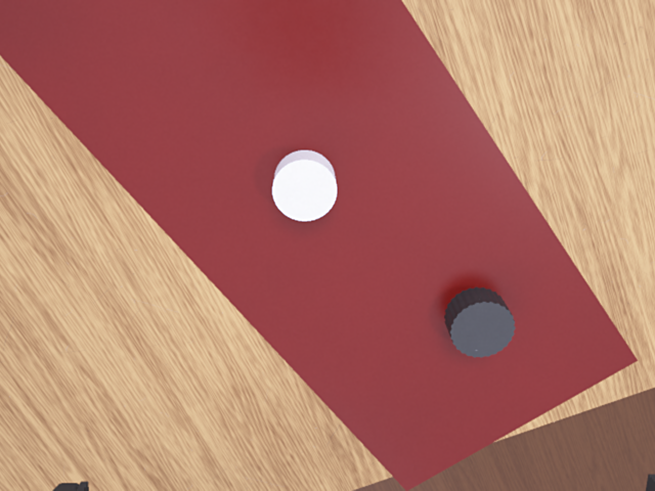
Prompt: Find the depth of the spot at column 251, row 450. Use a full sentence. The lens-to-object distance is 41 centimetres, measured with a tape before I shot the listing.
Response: Measured from the camera, the spot at column 251, row 450 is 41 centimetres away.

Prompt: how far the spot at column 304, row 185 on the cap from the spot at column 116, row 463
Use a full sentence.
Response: The direct distance between the spot at column 304, row 185 on the cap and the spot at column 116, row 463 works out to 23 centimetres.

